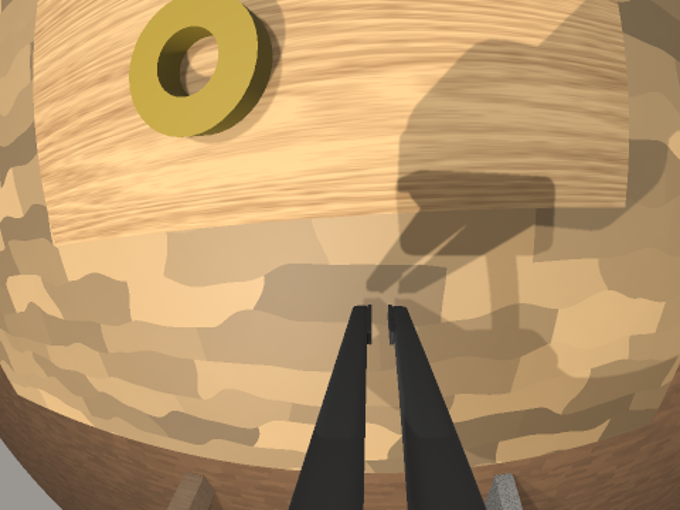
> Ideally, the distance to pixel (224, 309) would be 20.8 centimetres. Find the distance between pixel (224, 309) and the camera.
17.9 centimetres
